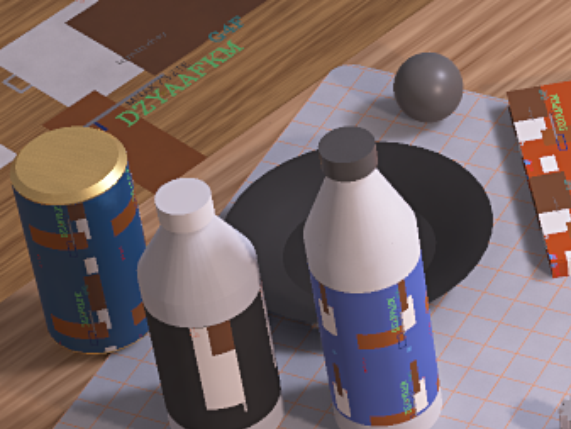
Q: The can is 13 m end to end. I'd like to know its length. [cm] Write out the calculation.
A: 13 m can't be right, so I'll go by the picture.
Depth ≈ 196.1 cm
Endpoints: (59, 130), (112, 351)
Span in the image = √((112 - 59)² + (351 - 130)²) = 227 px
Focal length ≈ 3460 px
True span = depth · span in the image / focal length = 196.1 · 227 / 3460 = 12.9 cm
